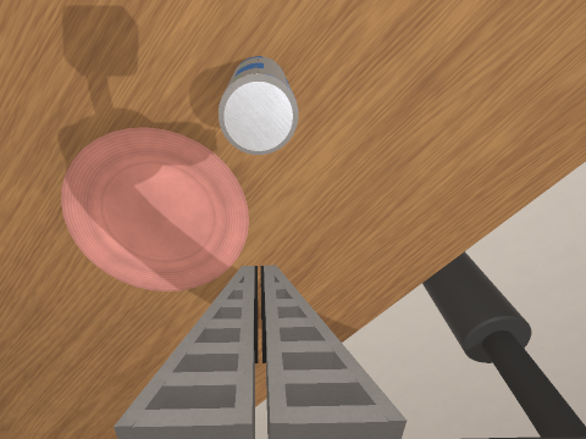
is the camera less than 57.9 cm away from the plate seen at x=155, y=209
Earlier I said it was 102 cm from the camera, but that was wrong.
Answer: yep
